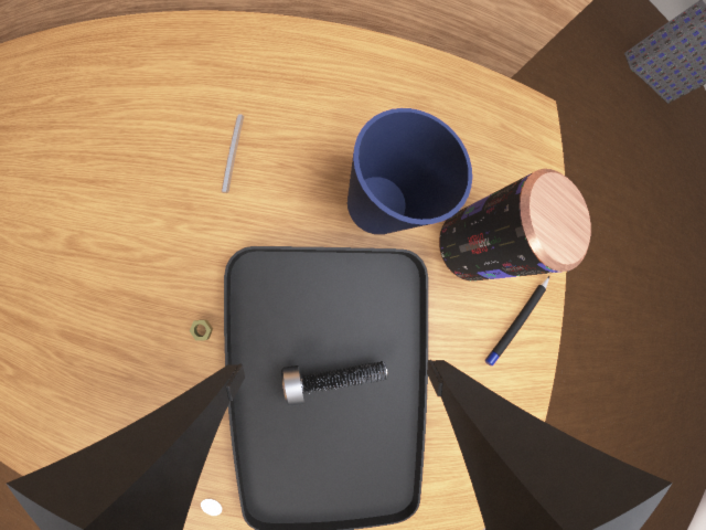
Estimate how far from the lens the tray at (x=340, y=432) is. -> 249 millimeters.
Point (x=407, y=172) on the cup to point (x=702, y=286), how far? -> 2664 millimeters.
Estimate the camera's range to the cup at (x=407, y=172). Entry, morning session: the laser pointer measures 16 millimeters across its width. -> 253 millimeters.
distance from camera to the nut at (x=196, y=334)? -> 235 millimeters.
